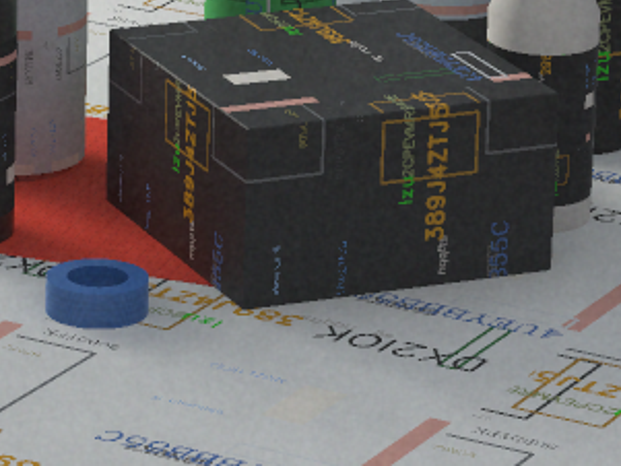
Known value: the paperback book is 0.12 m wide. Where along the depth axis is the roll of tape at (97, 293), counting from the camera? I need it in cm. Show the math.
Physical span ≈ 5.2 cm
Edge pixels: (46, 293), (147, 293)
Span in the image = 147 - 46 = 101 px
Focal length ≈ 4920 px
Depth = focal length · physical span / span in the image = 4920 · 5.2 / 101 = 253.3 cm
